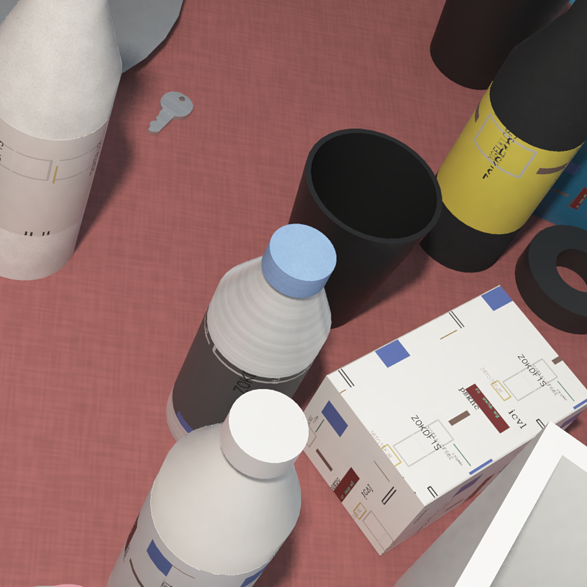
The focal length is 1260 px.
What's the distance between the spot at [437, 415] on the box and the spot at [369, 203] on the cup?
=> 13.7 cm
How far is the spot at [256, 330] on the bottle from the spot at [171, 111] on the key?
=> 25 cm
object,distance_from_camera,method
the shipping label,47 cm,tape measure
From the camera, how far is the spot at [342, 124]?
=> 80.5 cm
